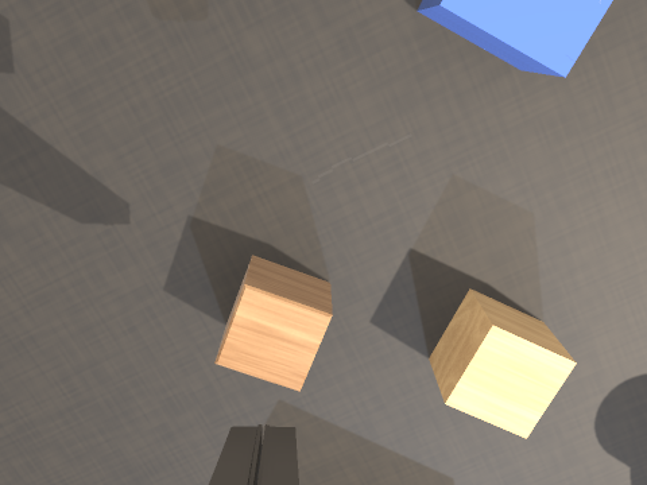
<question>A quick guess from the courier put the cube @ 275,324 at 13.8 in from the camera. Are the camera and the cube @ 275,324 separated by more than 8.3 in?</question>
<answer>No.</answer>
